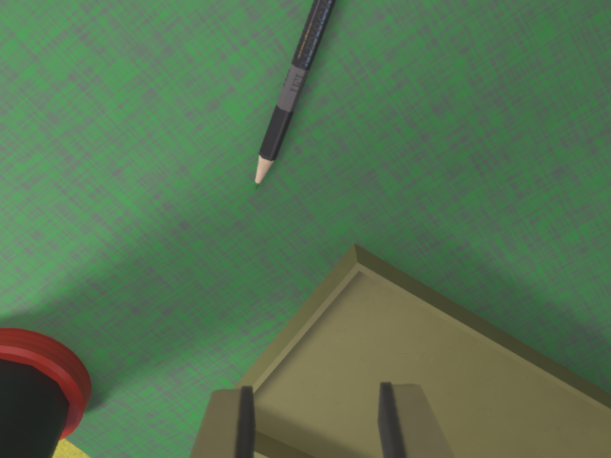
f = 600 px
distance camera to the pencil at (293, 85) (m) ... 0.297
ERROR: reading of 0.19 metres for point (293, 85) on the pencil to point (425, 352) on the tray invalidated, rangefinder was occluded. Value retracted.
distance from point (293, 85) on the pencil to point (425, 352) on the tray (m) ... 0.198
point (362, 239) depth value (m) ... 0.352
